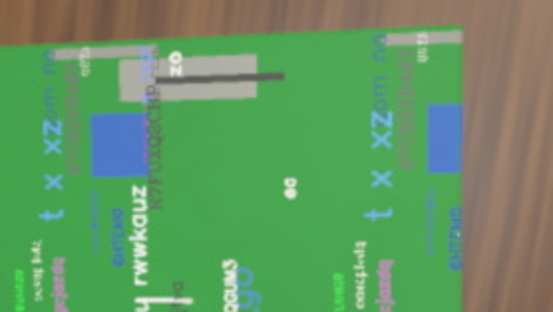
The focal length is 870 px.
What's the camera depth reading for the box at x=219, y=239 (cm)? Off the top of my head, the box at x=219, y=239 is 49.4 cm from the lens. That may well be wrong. 21.9
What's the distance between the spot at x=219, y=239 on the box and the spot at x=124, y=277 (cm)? 2.8
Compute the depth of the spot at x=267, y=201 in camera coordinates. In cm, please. 21.8
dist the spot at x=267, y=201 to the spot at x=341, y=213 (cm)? 1.9
